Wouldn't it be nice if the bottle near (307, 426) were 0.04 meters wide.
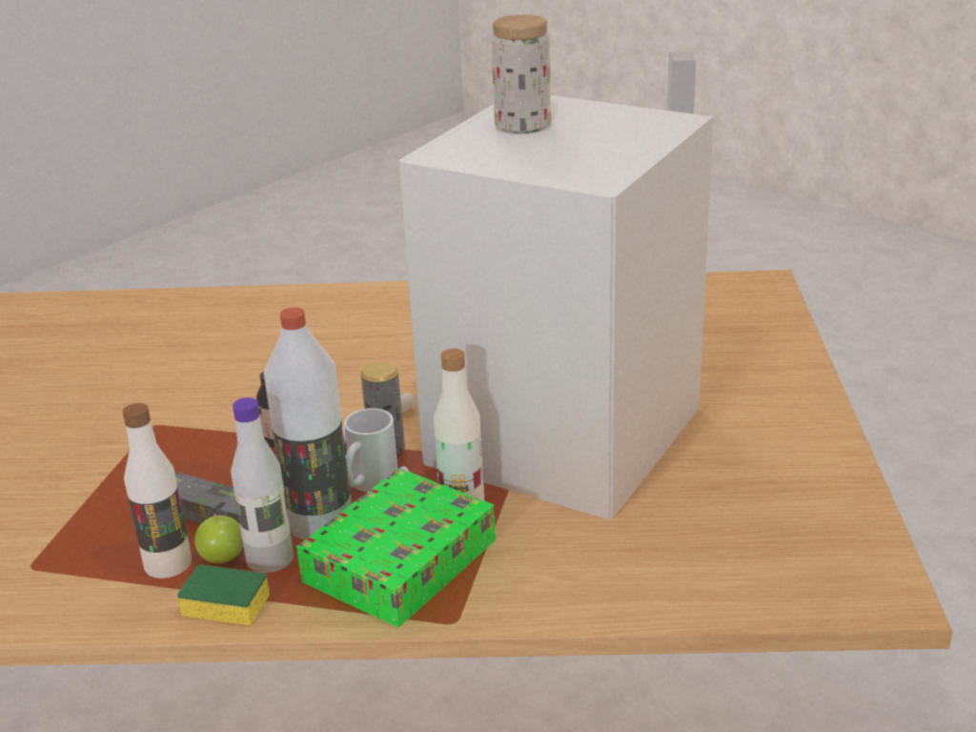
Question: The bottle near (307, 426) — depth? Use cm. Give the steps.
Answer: True size ≈ 8.6 cm
Edges: (272, 427), (340, 416)
Apparent size = √((340 - 272)² + (427 - 416)²) = 69 px
Focal length ≈ 1250 px
Depth = focal length × true size / apparent size = 1250 × 8.6 / 69 = 155.8 cm
